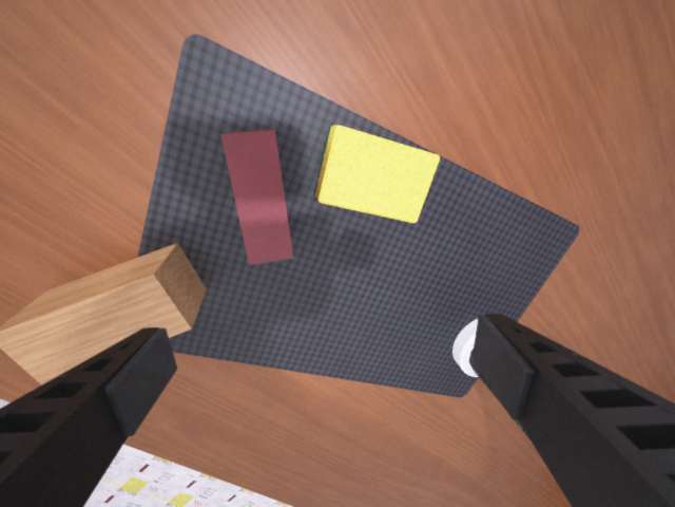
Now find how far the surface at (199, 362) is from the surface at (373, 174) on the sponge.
27.1 cm
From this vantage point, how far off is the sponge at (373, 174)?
24.8 cm
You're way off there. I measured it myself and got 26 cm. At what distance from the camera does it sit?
26 cm
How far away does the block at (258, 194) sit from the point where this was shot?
23.2 cm
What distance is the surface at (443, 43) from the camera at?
26.1 cm
